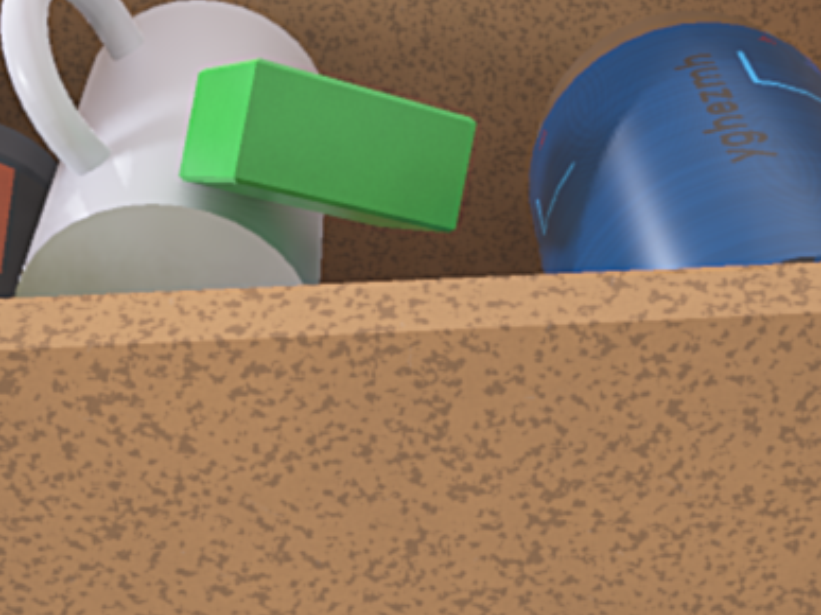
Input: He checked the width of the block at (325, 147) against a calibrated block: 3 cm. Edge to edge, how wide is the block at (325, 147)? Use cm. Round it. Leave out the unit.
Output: 3
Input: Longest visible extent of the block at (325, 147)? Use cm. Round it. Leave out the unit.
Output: 7
